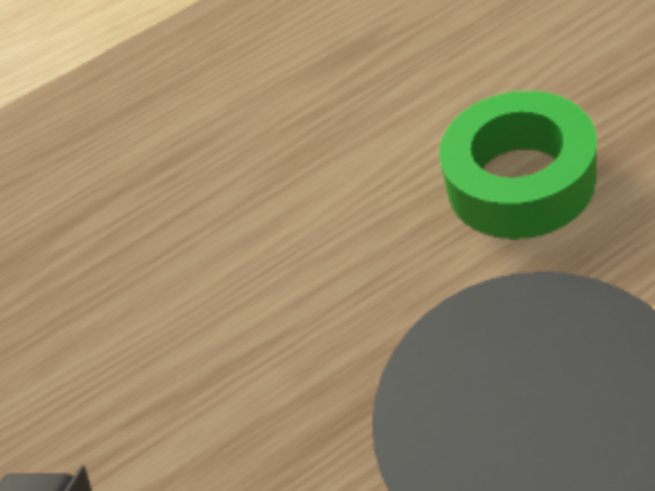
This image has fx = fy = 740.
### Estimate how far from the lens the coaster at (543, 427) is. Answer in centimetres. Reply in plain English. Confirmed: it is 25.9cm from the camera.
The depth is 25.9cm.

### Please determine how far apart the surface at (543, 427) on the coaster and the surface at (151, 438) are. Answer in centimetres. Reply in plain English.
It comes to 16cm.

